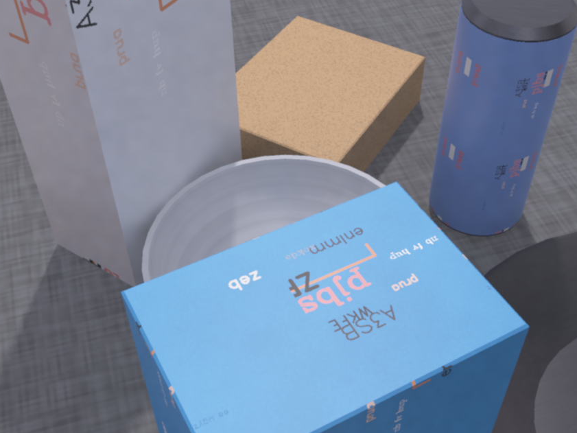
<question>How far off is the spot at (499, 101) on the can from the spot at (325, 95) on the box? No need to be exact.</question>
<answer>roughly 13 cm</answer>
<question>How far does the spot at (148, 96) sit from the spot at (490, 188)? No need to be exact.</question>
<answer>roughly 18 cm</answer>
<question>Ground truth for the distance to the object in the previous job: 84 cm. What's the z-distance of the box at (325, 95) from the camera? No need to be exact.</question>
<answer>roughly 47 cm</answer>
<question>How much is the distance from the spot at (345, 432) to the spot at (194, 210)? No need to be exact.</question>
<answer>roughly 24 cm</answer>
